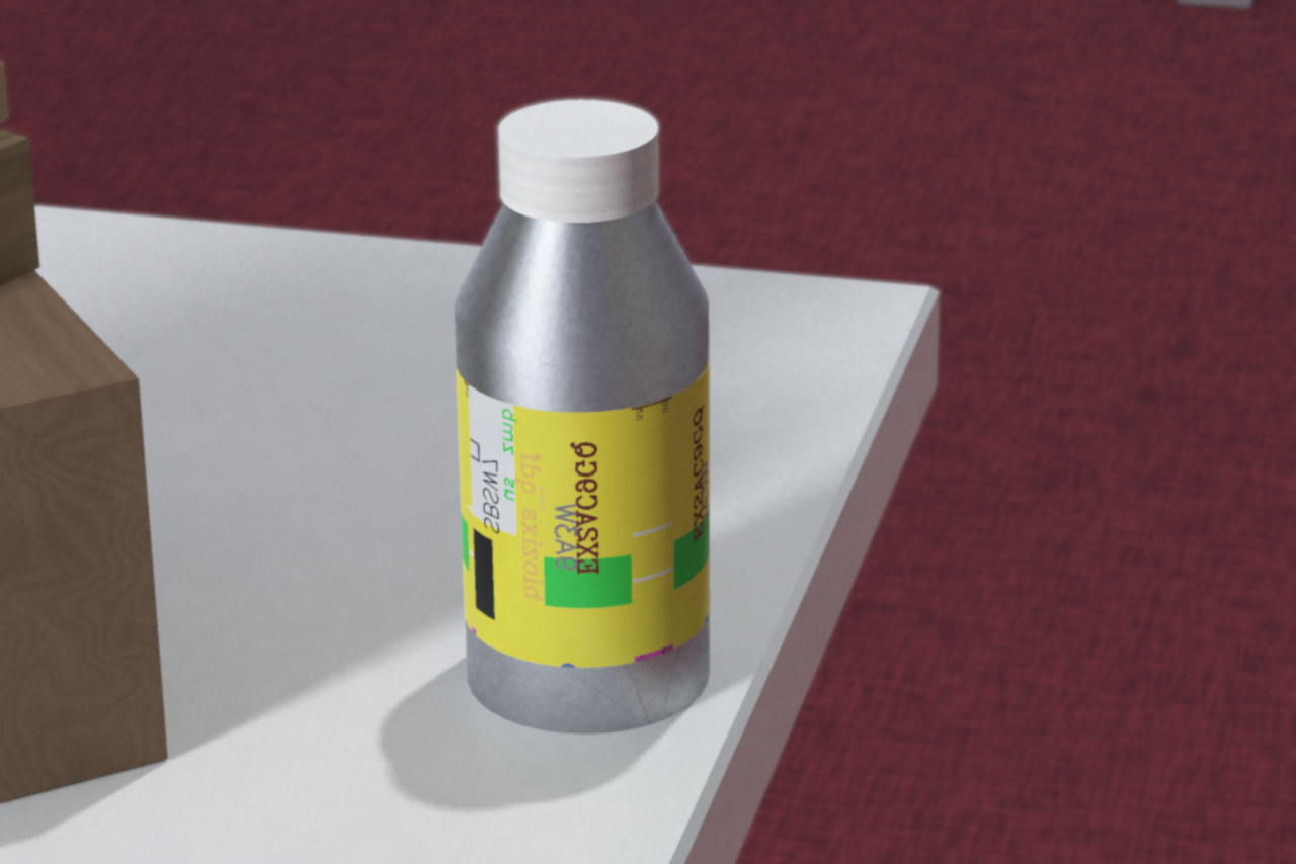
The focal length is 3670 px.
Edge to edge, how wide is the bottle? About 4.8 cm.
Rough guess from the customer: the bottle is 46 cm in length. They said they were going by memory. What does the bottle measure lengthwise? About 12.3 cm.
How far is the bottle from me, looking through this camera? About 68.8 cm.
